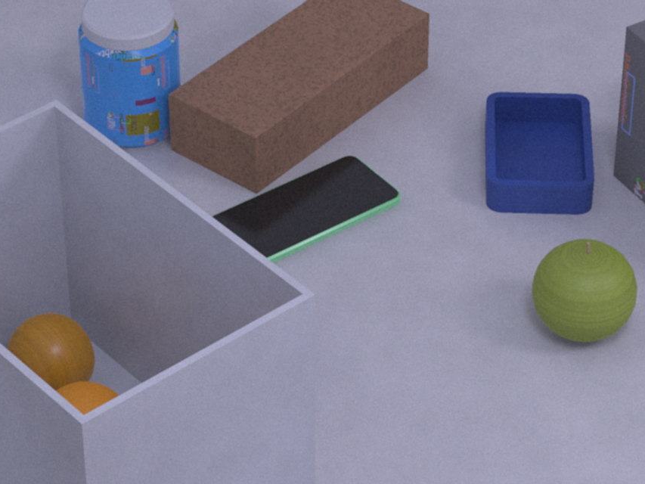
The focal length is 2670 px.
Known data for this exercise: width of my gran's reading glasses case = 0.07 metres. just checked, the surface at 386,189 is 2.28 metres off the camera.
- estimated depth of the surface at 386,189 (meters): 2.28
